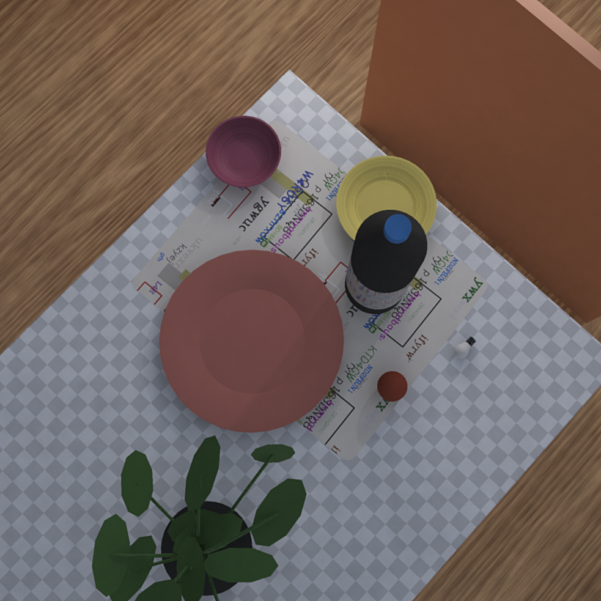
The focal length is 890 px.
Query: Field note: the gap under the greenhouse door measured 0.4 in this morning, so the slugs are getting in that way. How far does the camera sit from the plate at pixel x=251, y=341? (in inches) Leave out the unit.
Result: 50.2
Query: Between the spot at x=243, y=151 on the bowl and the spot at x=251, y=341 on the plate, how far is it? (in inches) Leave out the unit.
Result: 11.4
